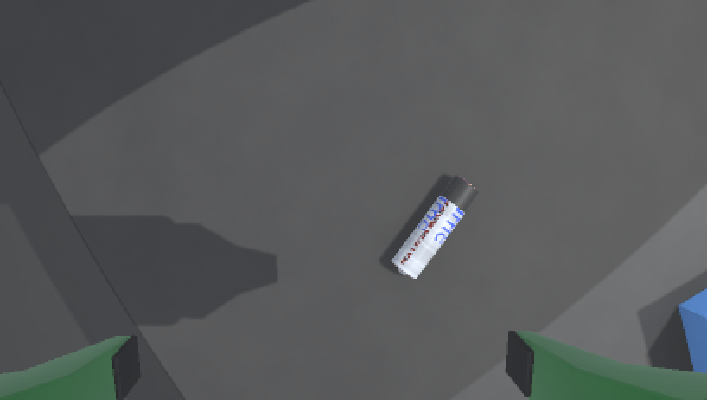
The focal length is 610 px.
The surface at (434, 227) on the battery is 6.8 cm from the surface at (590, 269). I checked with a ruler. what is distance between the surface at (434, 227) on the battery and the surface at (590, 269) Straight line: 6.8 cm.
